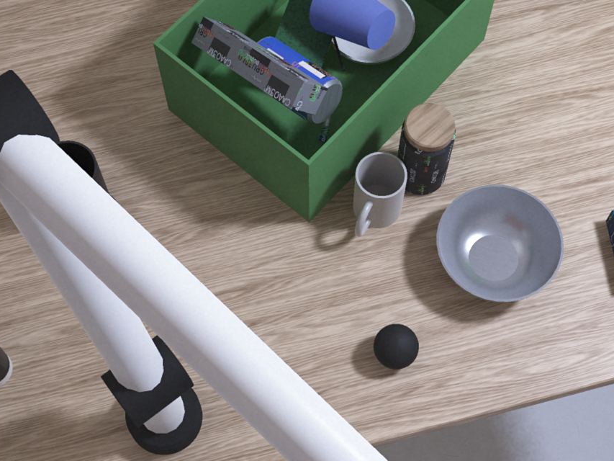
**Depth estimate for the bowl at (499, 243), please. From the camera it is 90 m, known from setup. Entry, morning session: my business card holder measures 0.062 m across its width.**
90 m can't be right. It looks like about 1.48 m.

